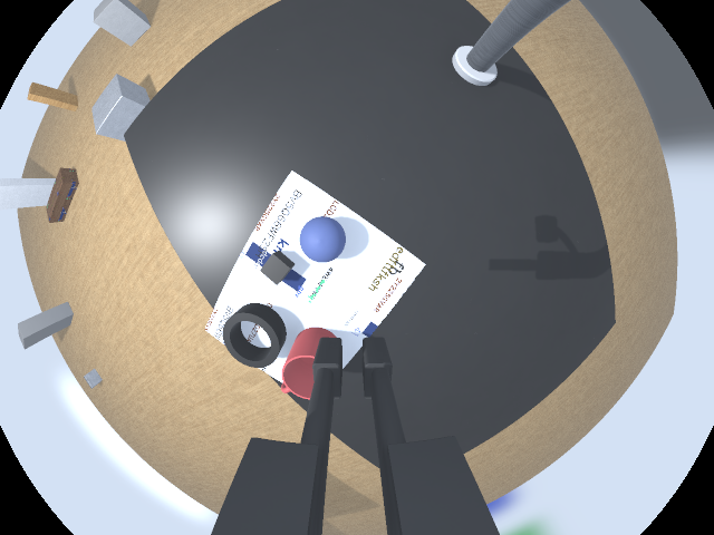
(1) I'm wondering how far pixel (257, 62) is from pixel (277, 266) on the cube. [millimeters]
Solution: 386 mm
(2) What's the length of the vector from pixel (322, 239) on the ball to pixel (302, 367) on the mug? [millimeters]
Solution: 237 mm
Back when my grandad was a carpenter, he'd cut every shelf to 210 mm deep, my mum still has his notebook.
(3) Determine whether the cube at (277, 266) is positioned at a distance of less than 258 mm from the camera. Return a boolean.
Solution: false
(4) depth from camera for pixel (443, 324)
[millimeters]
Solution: 412 mm
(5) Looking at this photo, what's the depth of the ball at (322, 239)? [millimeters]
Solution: 312 mm
